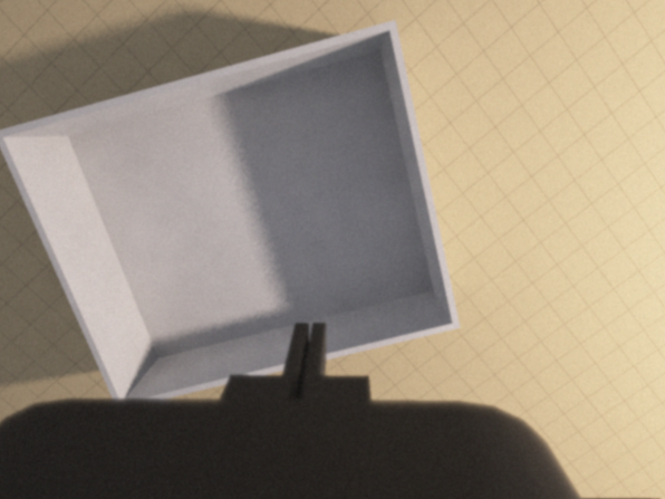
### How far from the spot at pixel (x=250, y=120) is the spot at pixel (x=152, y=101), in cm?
Roughly 6 centimetres in a straight line.

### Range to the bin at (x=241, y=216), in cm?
It's roughly 29.8 centimetres from the lens.

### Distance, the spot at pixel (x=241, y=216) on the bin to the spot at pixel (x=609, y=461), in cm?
Just about 34 centimetres.

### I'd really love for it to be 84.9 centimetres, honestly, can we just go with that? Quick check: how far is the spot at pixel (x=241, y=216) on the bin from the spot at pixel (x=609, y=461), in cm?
Somewhere around 34 centimetres.

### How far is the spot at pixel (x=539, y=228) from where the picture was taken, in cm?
The spot at pixel (x=539, y=228) sits about 29.8 centimetres away.

